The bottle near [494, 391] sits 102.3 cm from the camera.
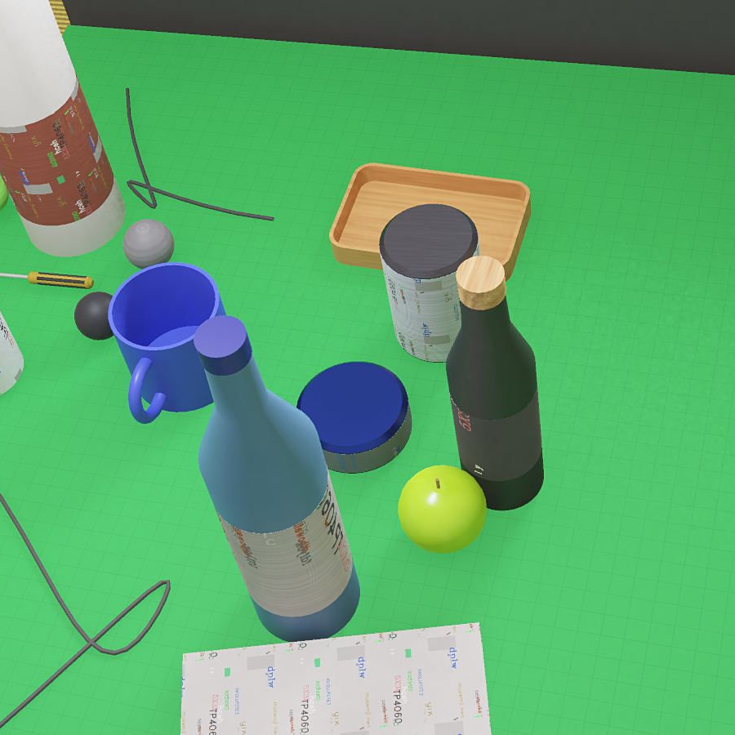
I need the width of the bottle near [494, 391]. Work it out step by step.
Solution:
Depth = 102.3 cm (as stated)
Opposite edges: (449, 386), (537, 379)
Span in the image = sqrt((537 - 449)**2 + (386 - 379)**2) = 88 px
Focal length ~ 1550 px
Real span = depth * span in the image / focal length = 102.3 * 88 / 1550 = 5.8 cm
